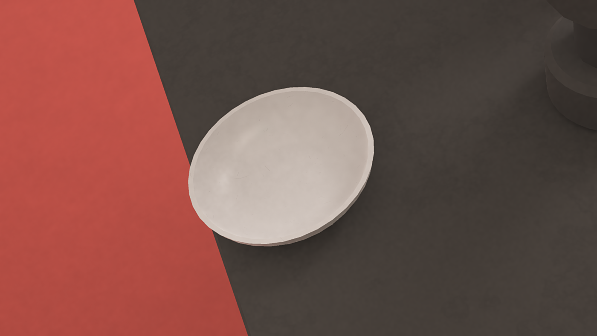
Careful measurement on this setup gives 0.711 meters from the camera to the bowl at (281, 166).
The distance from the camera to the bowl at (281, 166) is 0.711 meters.
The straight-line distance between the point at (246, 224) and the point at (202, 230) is 1.395 meters.
